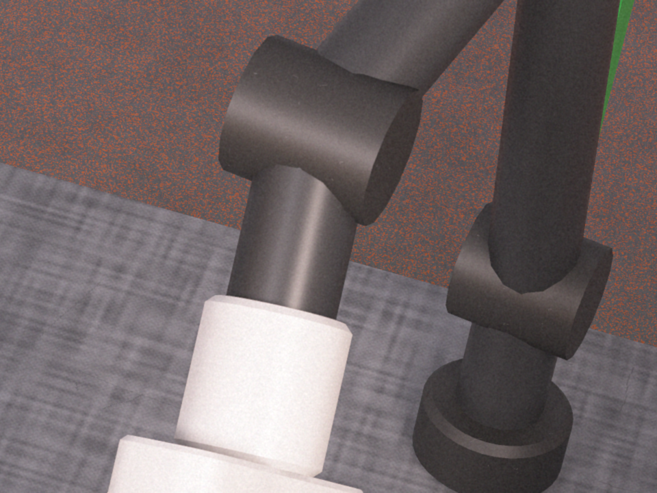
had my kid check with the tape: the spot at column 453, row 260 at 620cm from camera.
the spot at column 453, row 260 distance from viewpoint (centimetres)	620
